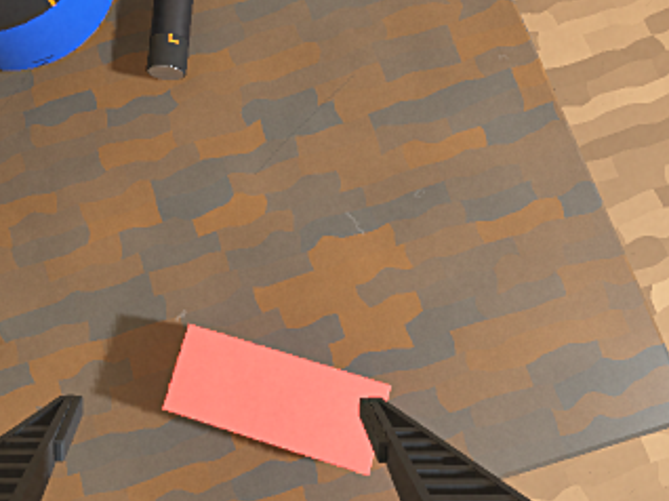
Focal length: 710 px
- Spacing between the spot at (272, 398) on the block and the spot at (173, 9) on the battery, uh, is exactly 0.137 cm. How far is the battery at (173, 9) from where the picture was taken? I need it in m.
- About 0.241 m.
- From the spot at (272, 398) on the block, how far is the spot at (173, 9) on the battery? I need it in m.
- That 0.137 cm doesn't fit this picture. I'd estimate 0.137 m.
